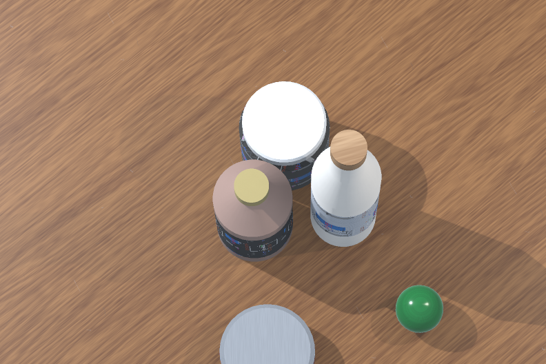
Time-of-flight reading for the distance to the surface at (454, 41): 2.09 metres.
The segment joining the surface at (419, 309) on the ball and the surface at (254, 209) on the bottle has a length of 0.2 metres.
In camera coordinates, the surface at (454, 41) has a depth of 2.09 metres.
